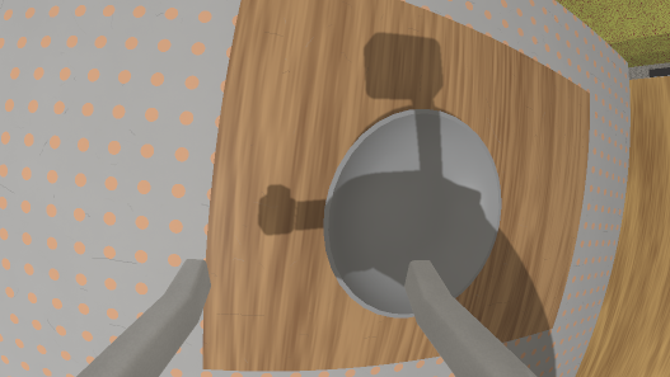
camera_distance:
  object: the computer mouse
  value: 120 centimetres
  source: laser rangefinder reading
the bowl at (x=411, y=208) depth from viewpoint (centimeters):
23.6
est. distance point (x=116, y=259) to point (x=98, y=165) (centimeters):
6.2
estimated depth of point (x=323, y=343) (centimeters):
23
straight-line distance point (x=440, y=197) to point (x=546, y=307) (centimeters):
22.4
